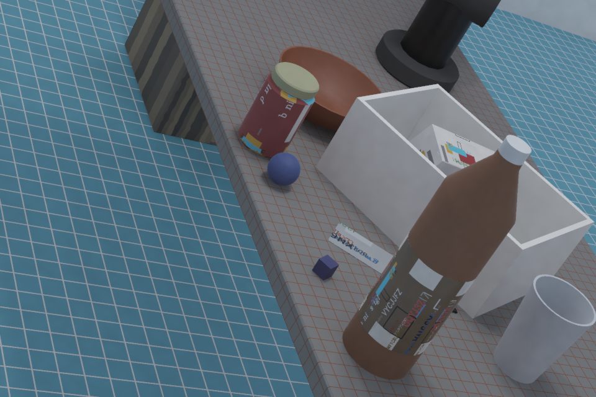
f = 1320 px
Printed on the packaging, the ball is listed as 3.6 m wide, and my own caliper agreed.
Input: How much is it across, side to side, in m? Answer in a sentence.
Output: I think there's been a mix-up: it looks like 0.04 m, not 3.6 m.
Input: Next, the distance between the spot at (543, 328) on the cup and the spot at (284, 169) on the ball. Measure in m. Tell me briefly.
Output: Around 0.38 m.
